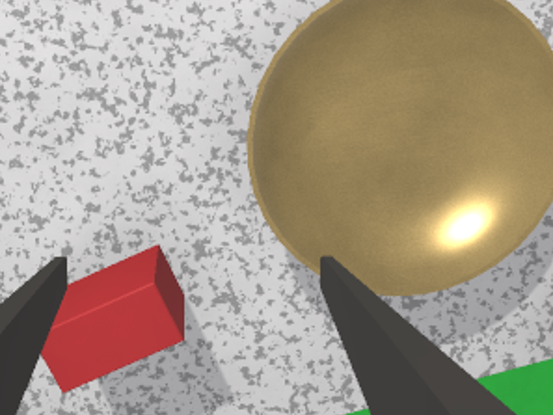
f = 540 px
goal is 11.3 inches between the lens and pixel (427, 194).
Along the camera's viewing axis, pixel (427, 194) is 13.1 inches out.
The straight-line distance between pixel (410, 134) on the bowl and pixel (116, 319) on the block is 7.5 inches.
